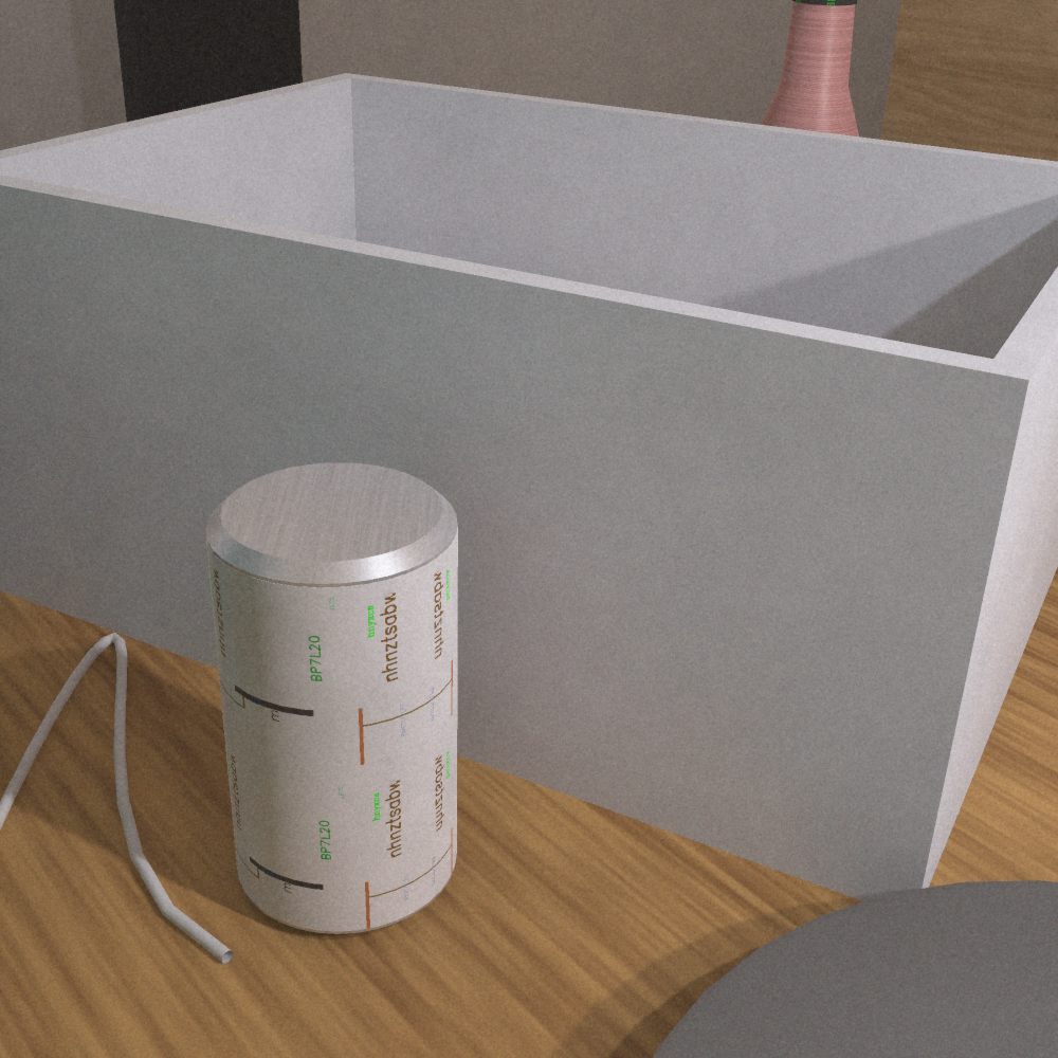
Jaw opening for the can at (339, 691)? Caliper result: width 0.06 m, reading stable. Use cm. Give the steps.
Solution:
Actual size: about 6.0 cm (given)
No estimate is needed, so the answer is 6.0 cm.
